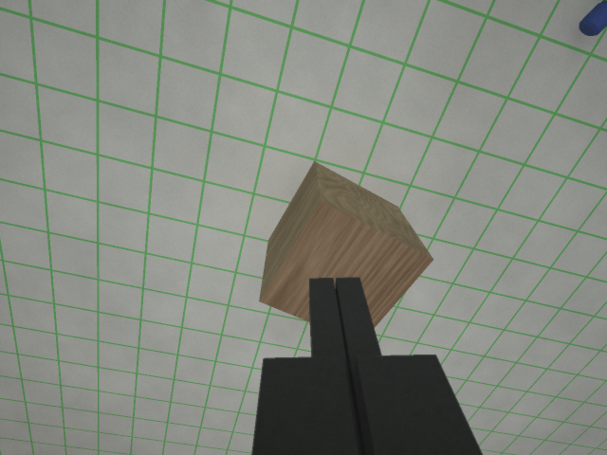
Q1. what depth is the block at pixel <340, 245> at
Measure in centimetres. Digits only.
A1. 12.3

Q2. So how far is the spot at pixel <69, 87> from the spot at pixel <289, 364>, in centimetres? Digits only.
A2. 15

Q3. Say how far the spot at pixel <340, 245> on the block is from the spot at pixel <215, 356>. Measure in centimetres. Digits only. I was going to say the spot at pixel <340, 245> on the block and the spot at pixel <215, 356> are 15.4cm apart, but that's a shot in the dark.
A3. 14.4

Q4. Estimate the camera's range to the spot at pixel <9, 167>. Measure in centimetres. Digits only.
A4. 15.7

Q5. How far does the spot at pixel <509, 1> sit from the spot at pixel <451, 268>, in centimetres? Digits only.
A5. 12.8

